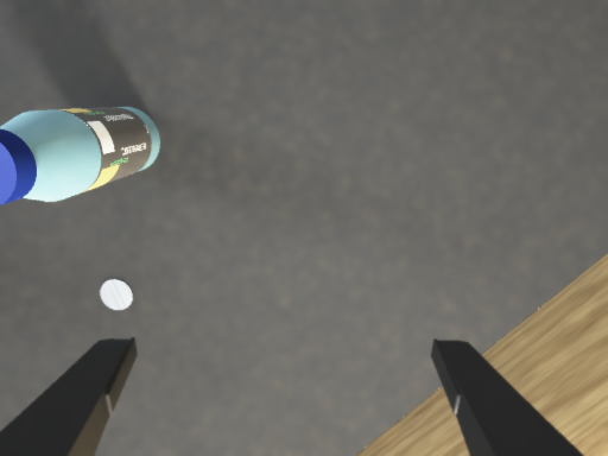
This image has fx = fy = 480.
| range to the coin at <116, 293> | 0.344m |
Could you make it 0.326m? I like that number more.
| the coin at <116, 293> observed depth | 0.344m |
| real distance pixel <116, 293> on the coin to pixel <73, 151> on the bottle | 0.155m |
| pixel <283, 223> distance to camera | 0.324m |
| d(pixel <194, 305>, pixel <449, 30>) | 0.248m |
